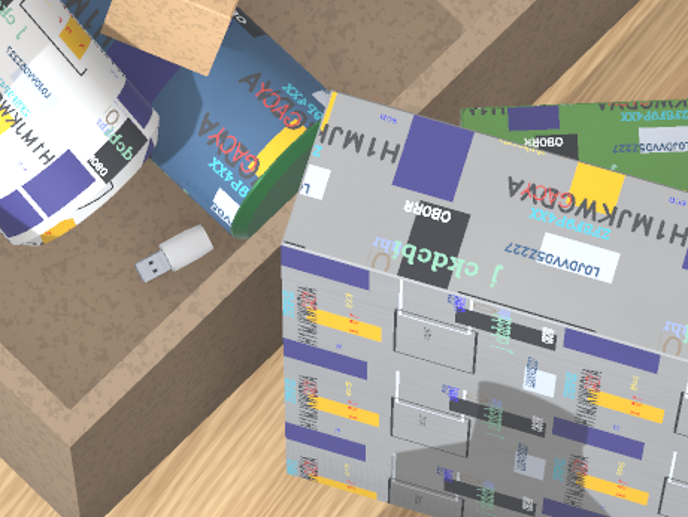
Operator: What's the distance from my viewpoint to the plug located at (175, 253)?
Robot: Roughly 223 centimeters.
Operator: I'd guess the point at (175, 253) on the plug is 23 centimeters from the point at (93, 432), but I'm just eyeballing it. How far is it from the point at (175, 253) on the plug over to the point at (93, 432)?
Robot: Roughly 14 centimeters.
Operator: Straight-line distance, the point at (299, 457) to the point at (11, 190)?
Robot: Roughly 15 centimeters.
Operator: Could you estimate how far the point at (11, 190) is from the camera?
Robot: Roughly 215 centimeters.
